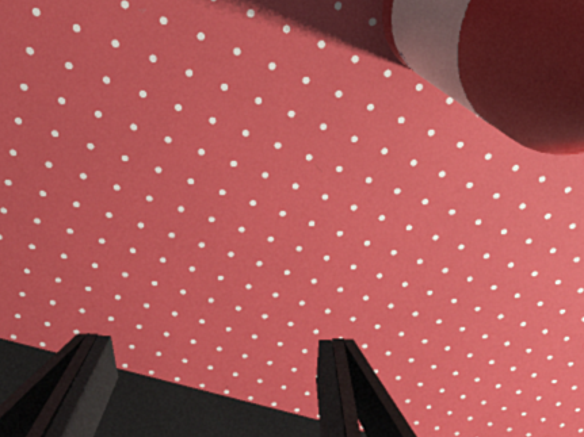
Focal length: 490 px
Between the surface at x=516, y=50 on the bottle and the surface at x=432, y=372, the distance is 217 mm.
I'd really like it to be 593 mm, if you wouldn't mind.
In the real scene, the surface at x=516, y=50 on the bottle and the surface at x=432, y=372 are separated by 217 mm, point to point.
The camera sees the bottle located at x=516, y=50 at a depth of 99 mm.
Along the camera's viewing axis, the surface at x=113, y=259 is 228 mm out.
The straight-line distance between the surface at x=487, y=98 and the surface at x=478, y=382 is 220 mm.
